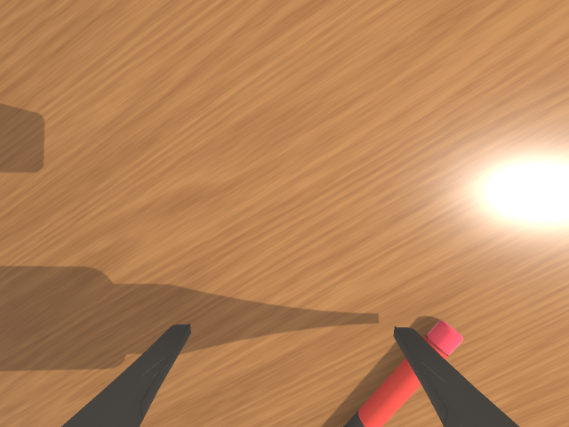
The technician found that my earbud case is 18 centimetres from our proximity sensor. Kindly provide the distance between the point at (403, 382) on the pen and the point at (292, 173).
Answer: approximately 10.3 centimetres
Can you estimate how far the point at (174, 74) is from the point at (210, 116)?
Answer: approximately 2.1 centimetres
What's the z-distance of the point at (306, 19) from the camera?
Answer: approximately 9.2 centimetres
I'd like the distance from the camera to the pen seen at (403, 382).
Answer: approximately 10.7 centimetres
